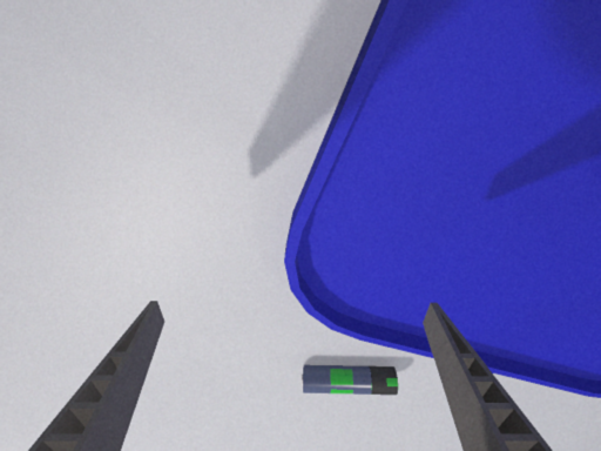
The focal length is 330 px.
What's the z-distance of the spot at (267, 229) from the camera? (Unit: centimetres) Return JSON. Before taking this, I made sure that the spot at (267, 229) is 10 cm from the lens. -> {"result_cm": 10}
